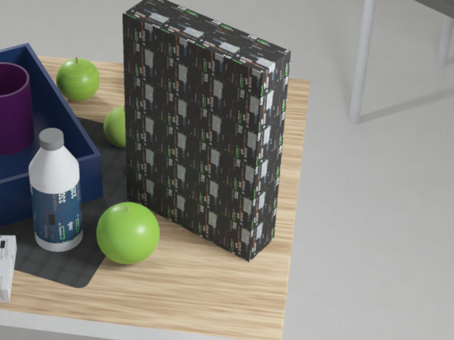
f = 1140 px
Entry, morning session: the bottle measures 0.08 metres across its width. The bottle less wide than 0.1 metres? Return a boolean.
True
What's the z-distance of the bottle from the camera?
Around 1.85 metres
